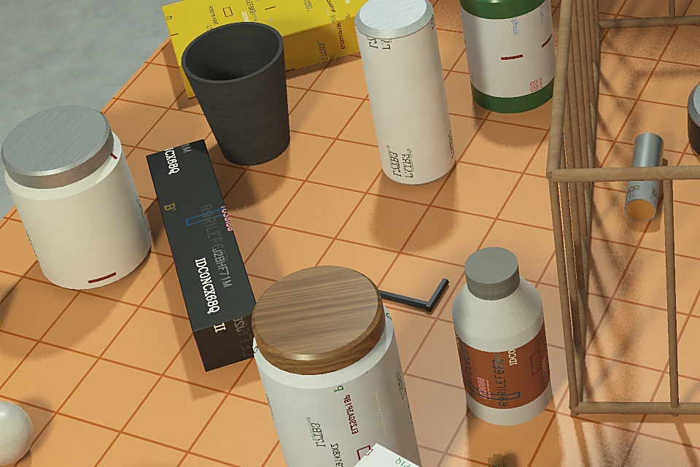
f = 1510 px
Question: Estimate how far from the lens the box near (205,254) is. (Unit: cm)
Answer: 99.4

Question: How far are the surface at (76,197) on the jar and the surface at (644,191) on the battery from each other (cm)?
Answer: 37.4

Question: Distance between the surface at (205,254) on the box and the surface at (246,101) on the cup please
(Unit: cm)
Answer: 13.4

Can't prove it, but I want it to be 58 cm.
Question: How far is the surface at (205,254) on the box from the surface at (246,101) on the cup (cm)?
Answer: 13.4

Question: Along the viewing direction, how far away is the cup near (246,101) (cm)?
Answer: 107.1

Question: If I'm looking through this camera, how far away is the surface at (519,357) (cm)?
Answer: 85.7

